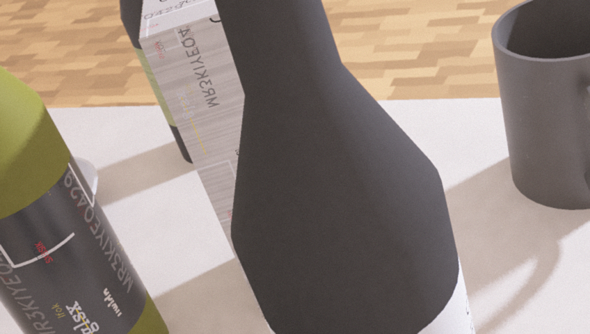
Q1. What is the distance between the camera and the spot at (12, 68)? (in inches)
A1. 107.7 inches

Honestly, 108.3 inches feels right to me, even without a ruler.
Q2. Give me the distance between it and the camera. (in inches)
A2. 107.7 inches

